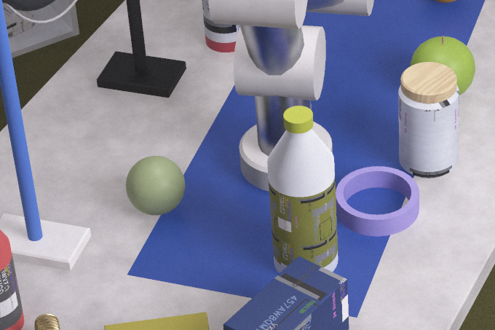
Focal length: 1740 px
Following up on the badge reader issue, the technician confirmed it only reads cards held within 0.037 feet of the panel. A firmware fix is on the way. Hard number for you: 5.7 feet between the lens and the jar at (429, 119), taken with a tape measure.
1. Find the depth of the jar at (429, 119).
5.7 feet
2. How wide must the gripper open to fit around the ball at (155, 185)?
approx. 0.2 feet
